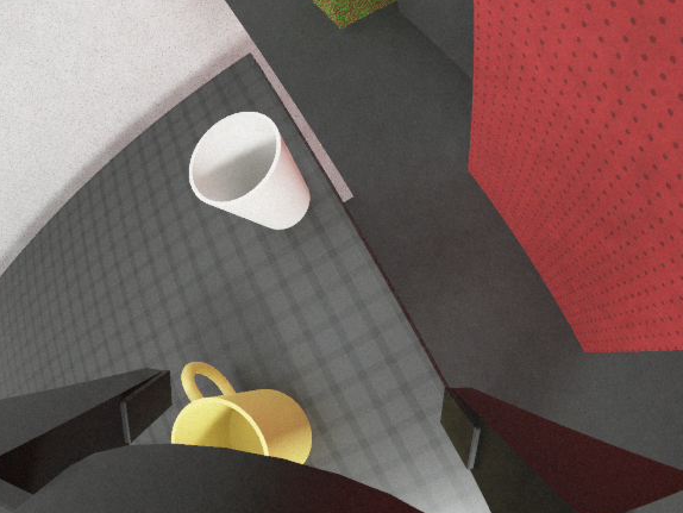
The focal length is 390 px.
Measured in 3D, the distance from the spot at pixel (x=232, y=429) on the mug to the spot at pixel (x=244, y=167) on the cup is 9.2 inches.
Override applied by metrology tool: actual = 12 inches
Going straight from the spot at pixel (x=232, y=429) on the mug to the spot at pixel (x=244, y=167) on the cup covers 12 inches.
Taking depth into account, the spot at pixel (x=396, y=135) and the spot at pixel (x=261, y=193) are 52.8 inches apart.
